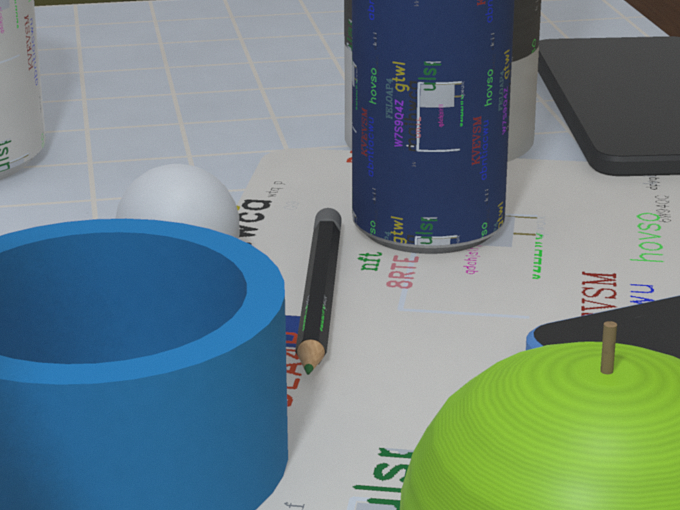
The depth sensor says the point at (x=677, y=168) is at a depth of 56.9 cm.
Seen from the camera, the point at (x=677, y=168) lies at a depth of 56.9 cm.
